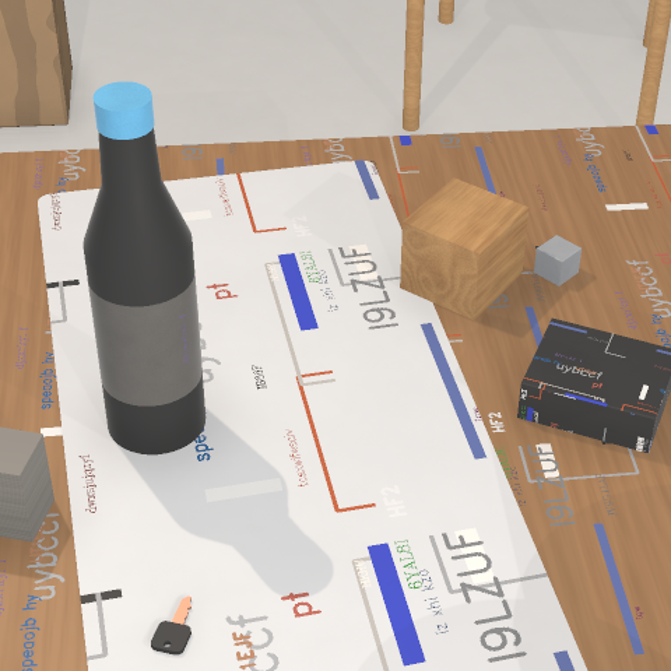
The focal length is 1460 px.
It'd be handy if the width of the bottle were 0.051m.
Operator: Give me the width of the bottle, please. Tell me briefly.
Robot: I'd put it at 0.059m.
